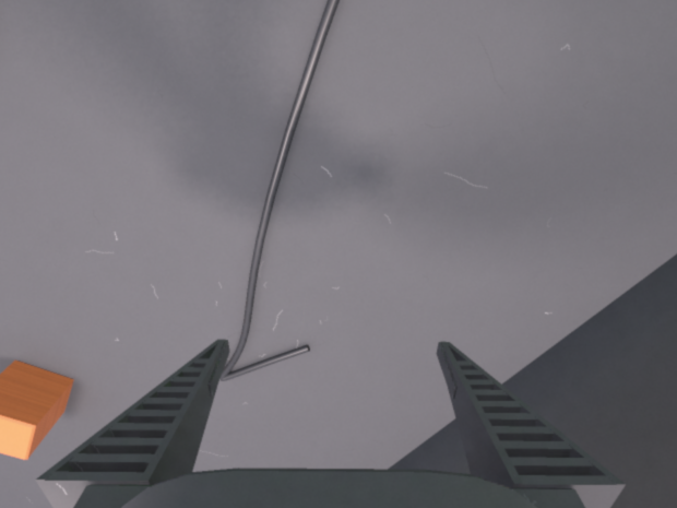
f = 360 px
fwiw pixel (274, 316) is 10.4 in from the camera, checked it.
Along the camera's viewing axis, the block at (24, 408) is 10.2 in out.
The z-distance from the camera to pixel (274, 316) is 10.4 in.
